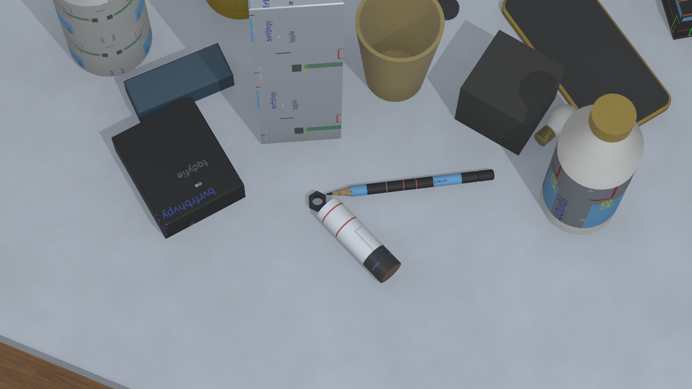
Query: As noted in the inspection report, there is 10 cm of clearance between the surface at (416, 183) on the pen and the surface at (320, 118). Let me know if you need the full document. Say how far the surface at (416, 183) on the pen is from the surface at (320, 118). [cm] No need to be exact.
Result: 10 cm
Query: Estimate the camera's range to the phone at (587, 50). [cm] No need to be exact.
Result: 140 cm
